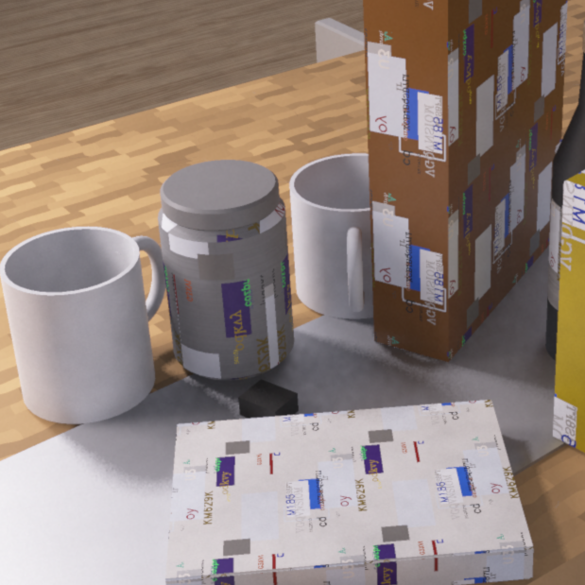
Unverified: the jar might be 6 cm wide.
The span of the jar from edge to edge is 7.9 cm.
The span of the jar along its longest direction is 14.3 cm.
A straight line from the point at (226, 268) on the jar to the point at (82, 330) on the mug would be 9.4 cm long.
